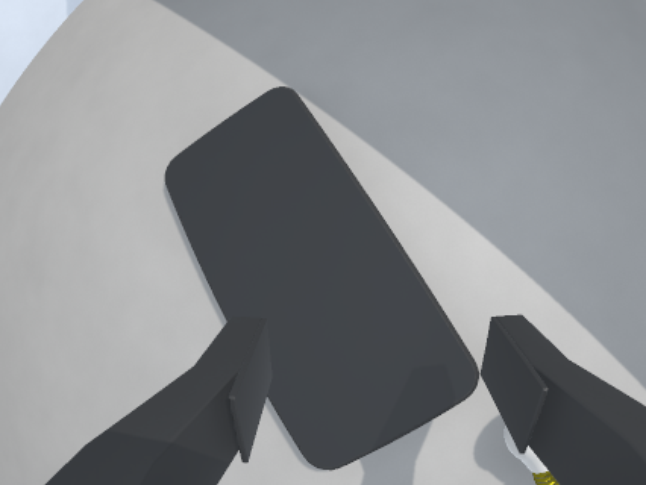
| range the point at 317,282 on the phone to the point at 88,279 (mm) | 132 |
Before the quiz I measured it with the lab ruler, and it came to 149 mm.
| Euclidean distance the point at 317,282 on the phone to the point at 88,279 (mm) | 149 |
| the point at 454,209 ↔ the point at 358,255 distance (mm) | 49 |
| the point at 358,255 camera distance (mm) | 162 |
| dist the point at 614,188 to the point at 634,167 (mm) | 20 |
